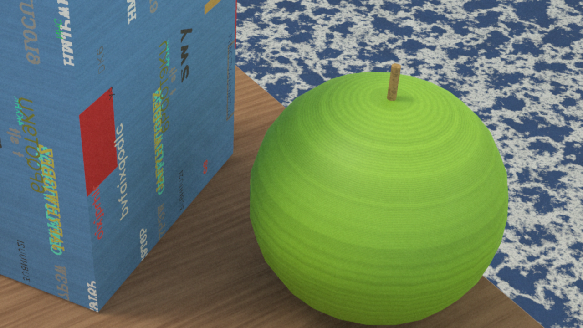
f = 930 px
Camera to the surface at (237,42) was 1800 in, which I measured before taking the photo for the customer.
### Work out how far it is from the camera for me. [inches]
About 85.9 in, going by the photo. Is 1800 in a typo?

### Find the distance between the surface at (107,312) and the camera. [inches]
approx. 10.9 in

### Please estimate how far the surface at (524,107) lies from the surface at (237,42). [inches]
approx. 26.3 in

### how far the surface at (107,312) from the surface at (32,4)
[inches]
approx. 3.9 in

